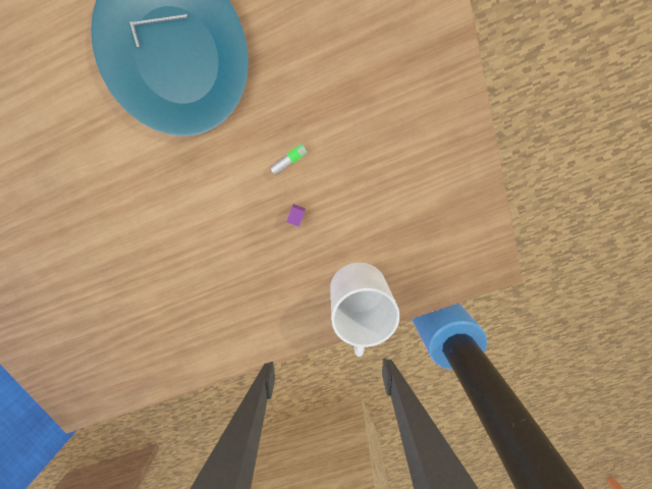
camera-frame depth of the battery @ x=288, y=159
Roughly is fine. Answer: 0.35 m.
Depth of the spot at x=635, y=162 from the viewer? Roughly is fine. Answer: It's roughly 1.11 m from the lens.
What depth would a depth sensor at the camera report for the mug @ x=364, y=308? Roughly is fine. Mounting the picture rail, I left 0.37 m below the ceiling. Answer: The camera is 0.43 m from the mug @ x=364, y=308.
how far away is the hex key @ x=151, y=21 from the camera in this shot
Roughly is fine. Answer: The hex key @ x=151, y=21 sits about 0.31 m away.
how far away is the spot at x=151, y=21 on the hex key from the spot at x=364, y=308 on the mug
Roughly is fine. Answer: About 0.44 m.
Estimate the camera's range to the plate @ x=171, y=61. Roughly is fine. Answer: Its depth is about 0.33 m.
